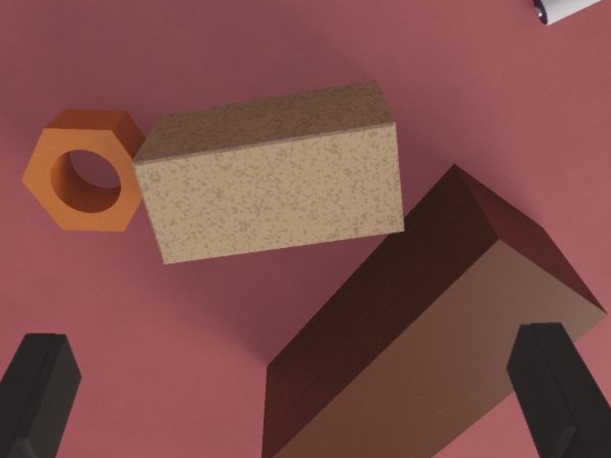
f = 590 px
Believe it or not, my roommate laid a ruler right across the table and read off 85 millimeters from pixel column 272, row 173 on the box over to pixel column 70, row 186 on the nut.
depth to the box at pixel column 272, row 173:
172 millimeters
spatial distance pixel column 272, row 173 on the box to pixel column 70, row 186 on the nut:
85 millimeters
